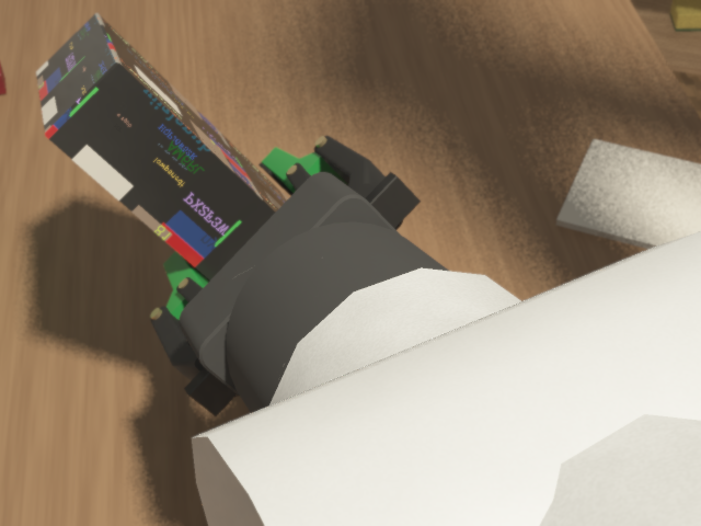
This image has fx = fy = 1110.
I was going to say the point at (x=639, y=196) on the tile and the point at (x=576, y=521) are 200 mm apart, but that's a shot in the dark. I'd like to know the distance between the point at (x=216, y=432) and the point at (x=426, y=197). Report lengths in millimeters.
414 mm
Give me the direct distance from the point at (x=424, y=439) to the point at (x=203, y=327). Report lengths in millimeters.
160 mm
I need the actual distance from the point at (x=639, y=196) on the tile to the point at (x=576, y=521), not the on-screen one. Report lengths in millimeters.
449 mm
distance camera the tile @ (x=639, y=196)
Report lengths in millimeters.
597 mm
